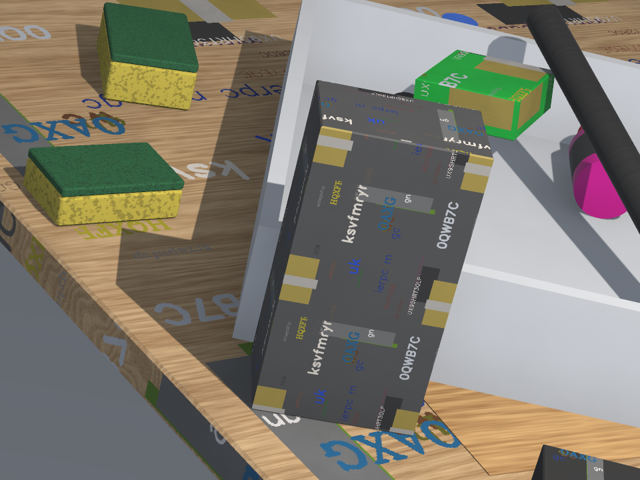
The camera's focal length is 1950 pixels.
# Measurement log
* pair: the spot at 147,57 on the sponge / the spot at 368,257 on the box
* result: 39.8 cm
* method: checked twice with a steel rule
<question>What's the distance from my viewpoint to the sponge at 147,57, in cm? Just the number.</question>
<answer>136.9</answer>
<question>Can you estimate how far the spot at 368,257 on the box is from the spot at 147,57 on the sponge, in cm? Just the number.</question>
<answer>39.8</answer>
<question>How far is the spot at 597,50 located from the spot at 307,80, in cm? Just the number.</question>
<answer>33.5</answer>
